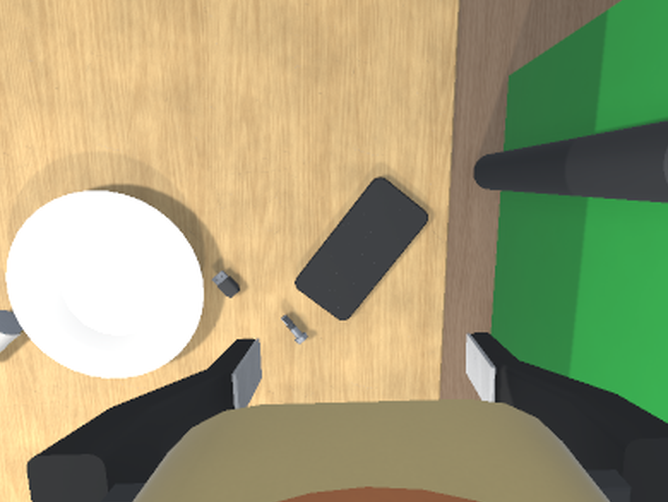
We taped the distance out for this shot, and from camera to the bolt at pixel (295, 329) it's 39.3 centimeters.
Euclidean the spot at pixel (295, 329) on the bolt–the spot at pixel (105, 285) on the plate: 18.1 centimeters.
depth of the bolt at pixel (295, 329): 39.3 centimeters.
